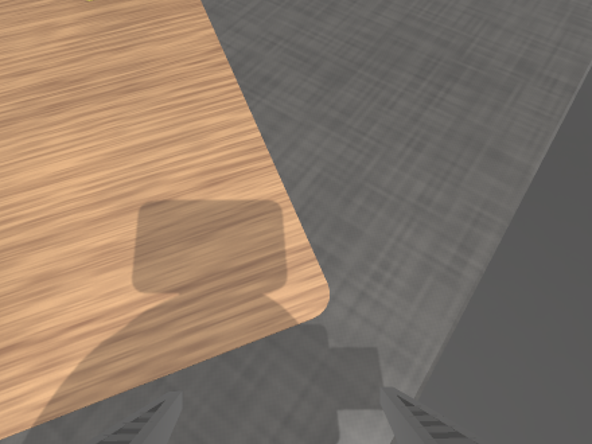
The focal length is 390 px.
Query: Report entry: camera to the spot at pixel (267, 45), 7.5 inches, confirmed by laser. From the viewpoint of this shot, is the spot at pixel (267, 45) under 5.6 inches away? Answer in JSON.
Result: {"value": false}
